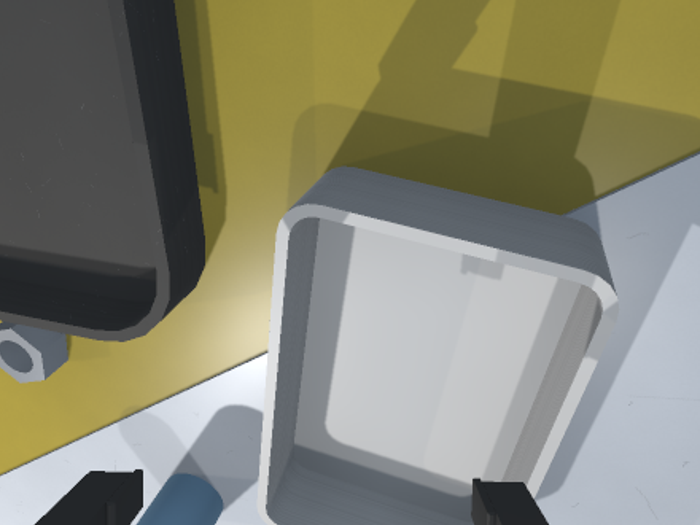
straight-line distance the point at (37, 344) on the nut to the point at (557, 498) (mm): 208
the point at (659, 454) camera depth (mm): 174
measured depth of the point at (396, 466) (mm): 207
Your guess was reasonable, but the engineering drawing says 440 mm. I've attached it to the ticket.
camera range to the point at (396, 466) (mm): 440
